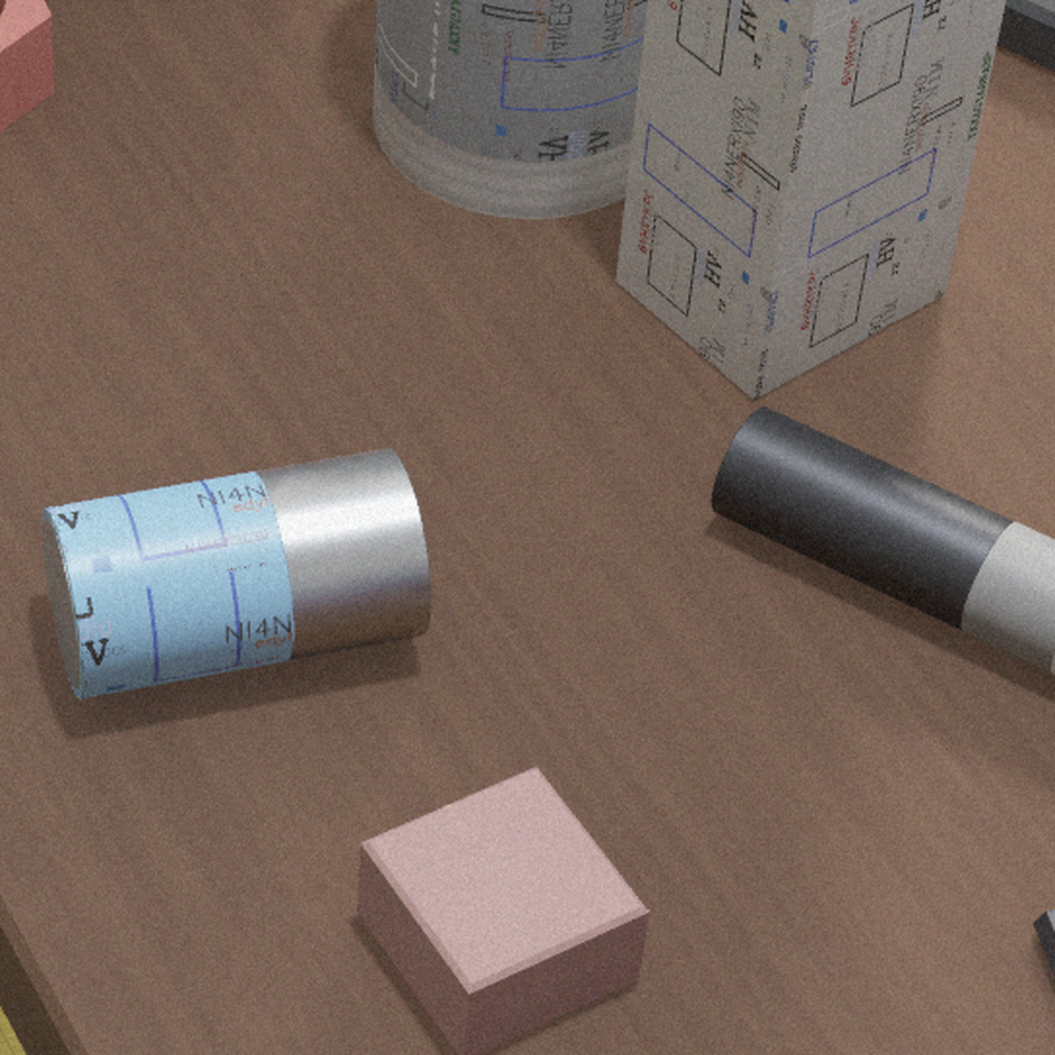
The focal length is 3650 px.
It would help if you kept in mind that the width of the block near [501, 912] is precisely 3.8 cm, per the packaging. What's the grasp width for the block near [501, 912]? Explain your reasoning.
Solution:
Actual span = 3.8 cm (from the question)
So the width is 3.8 cm.
